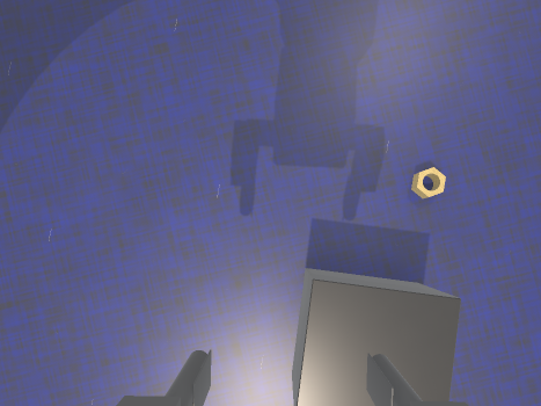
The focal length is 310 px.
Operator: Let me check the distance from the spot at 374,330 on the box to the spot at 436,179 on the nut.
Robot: Somewhere around 6.5 in.
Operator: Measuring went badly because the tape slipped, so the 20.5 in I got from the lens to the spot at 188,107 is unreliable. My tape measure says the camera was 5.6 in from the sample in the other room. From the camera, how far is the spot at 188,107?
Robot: Somewhere near 12.9 in.
